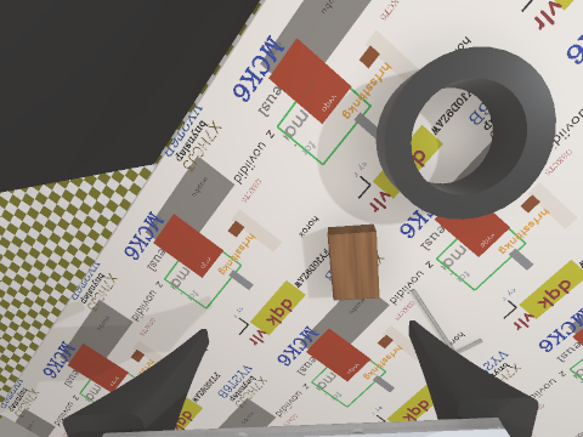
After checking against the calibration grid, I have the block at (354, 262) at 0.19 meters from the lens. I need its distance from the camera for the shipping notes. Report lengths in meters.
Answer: 0.19m
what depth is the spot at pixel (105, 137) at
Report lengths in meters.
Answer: 0.597m
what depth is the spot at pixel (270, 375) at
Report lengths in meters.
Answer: 0.244m
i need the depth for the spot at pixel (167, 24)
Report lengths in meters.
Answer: 0.52m
